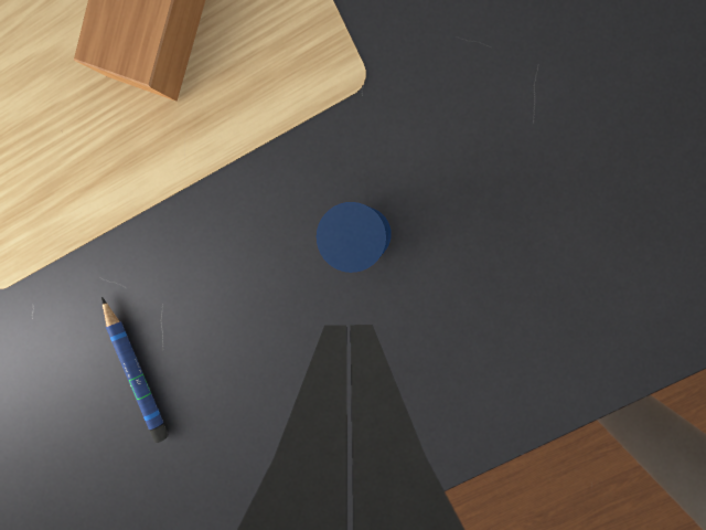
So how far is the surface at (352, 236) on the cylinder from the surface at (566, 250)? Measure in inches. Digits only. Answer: 5.4
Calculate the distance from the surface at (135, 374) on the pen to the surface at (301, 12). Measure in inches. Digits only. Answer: 10.4
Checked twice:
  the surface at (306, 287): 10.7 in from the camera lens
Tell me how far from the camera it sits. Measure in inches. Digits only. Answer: 10.7
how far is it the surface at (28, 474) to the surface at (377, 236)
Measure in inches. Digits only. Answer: 13.3
